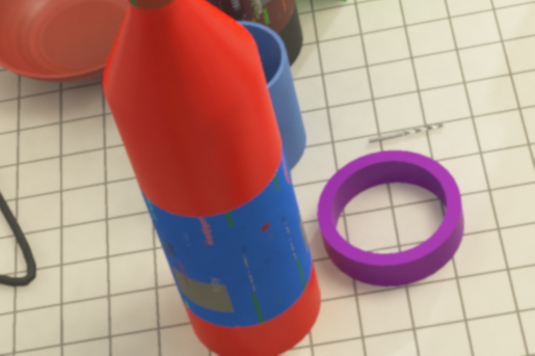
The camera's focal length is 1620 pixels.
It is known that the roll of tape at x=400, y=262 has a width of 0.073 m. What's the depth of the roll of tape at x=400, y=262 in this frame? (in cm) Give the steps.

Actual span ≈ 7.3 cm (your figure)
Edge pixels: (321, 232), (461, 204)
Span in the image = √((461 − 321)² + (232 − 204)²) = 143 px
Distance = focal length × actual span / span in the image = 1620 × 7.3 / 143 = 82.7 cm
